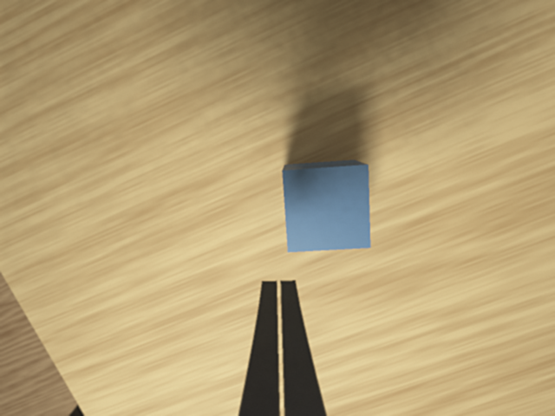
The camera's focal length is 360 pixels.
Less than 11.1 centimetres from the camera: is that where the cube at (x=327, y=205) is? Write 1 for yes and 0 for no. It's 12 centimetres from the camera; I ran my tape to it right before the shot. 0
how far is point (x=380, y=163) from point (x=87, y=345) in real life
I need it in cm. about 15.5 centimetres
